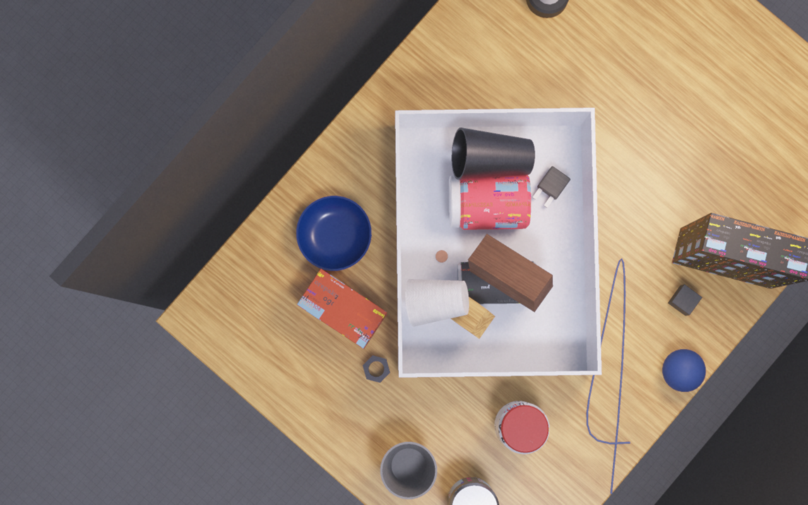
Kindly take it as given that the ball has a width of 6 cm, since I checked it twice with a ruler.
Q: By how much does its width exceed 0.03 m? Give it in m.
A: 0.03
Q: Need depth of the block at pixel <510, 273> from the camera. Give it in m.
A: 1.82
